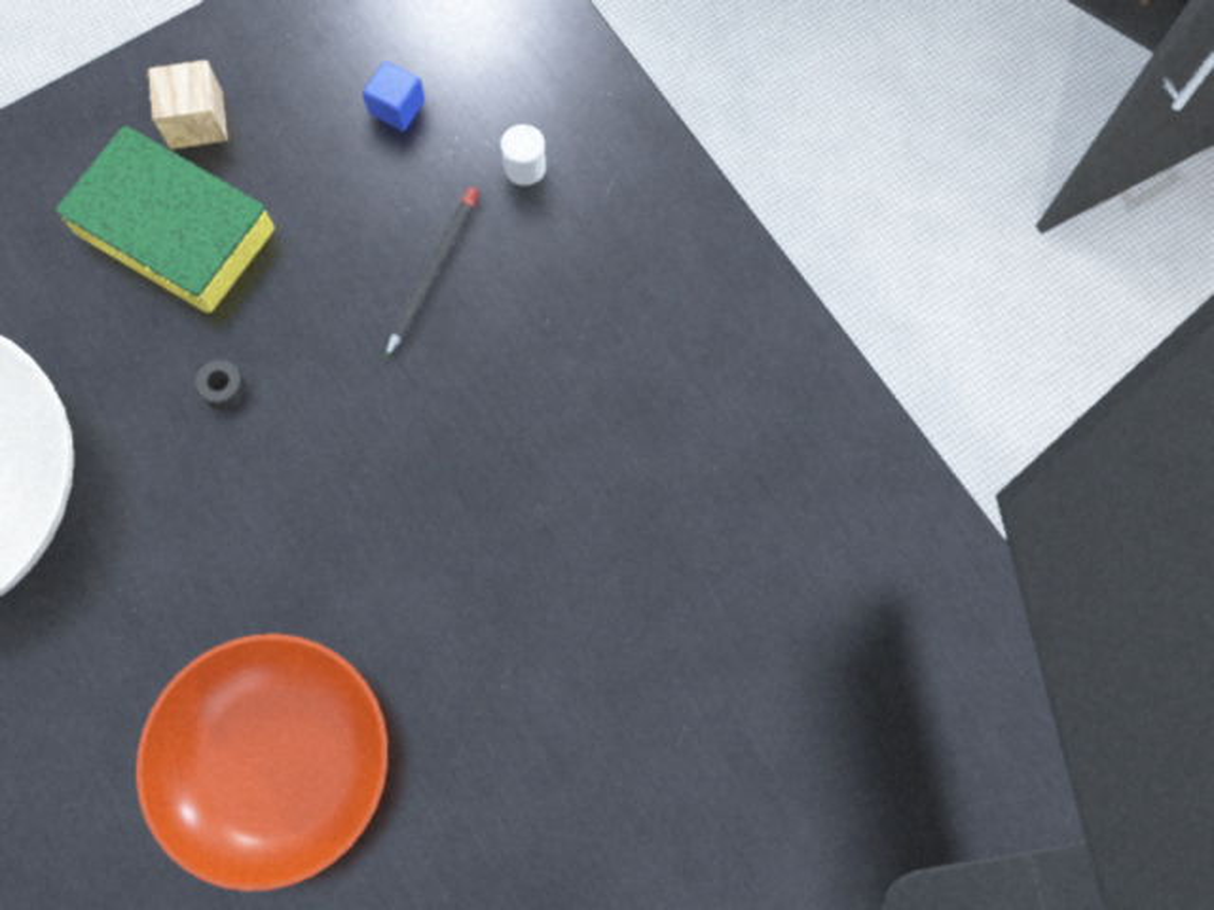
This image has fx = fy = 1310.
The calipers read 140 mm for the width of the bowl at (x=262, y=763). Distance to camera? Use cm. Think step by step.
True size = 14.0 cm (as stated)
Opposite edges: (137, 763), (386, 763)
Size in pixels = 386 − 137 = 249 px
Depth = focal length × true size / size in pixels = 1310 × 14.0 / 249 = 73.7 cm
